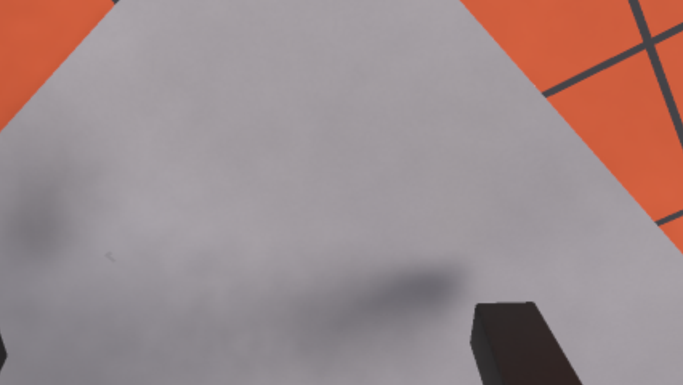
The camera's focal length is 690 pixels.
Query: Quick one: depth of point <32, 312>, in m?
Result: around 0.125 metres
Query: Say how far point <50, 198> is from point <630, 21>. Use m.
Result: around 0.096 metres
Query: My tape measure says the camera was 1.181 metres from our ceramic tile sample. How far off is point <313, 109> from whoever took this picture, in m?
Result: around 0.107 metres
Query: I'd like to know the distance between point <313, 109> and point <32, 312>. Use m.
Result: around 0.066 metres
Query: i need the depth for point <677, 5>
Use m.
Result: around 0.102 metres
